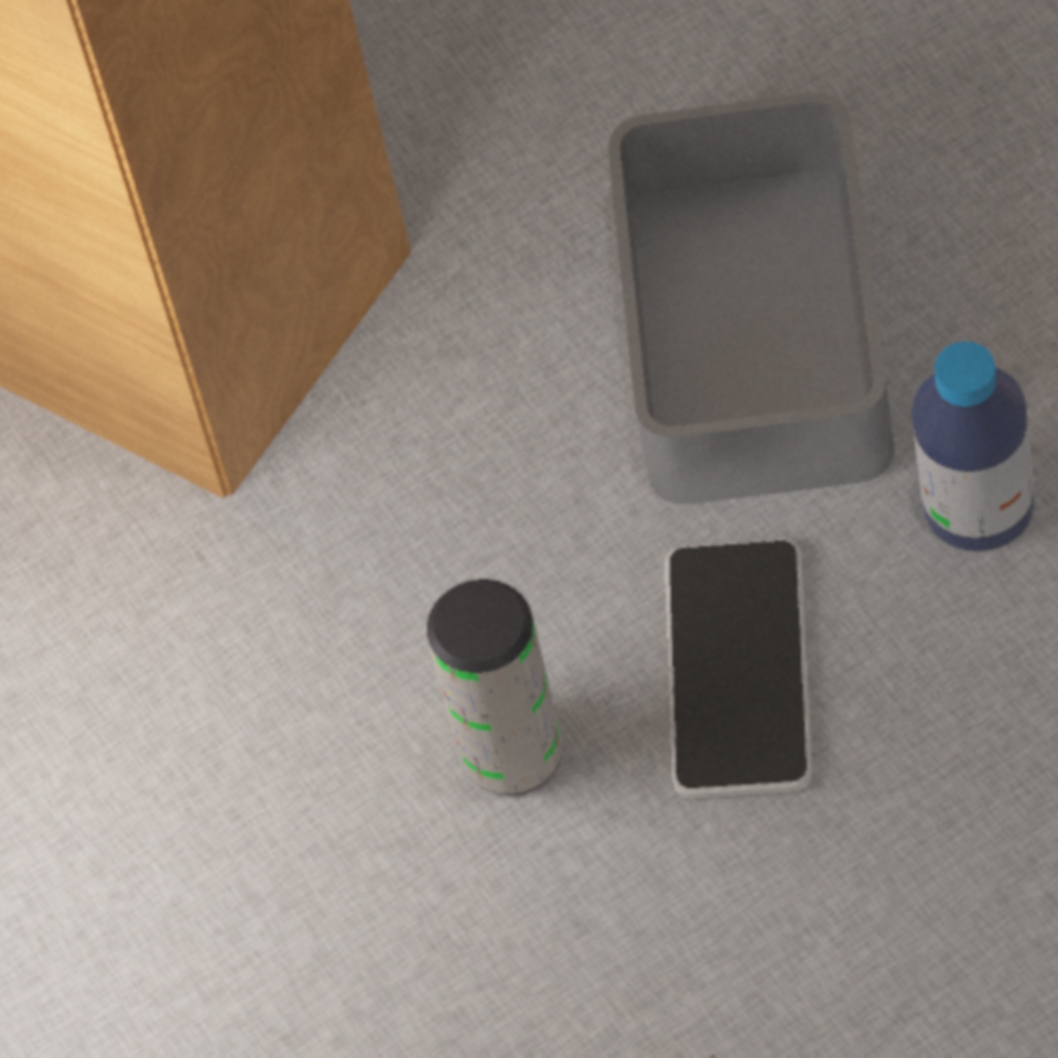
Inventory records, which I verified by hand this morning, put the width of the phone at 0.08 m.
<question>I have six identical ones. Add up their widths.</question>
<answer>0.48 m</answer>
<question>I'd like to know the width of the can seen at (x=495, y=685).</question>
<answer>0.06 m</answer>
